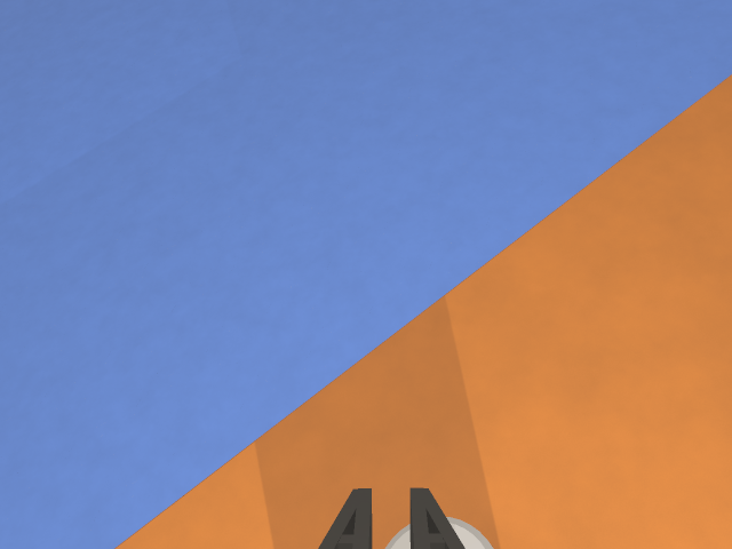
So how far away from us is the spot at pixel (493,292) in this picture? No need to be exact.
Roughly 0.59 m from the viewpoint.
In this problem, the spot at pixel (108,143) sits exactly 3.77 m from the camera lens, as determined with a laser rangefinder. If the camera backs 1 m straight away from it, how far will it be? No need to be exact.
Going by the figure you gave, it's 4.77 m.
